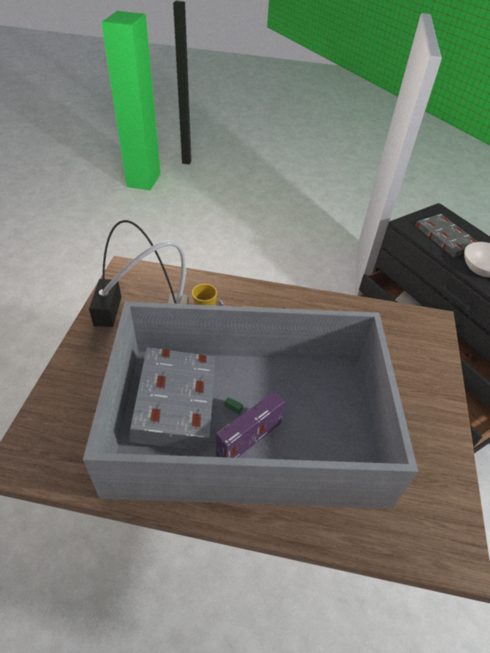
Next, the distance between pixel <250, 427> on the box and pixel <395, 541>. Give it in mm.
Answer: I get 360 millimetres.
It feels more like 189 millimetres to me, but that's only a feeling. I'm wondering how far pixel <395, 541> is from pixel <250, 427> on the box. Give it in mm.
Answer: Around 360 millimetres.
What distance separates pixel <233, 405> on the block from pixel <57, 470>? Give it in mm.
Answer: Around 402 millimetres, point to point.
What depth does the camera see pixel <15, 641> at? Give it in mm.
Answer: Somewhere near 1402 millimetres.
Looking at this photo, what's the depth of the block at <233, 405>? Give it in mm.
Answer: Approximately 1107 millimetres.
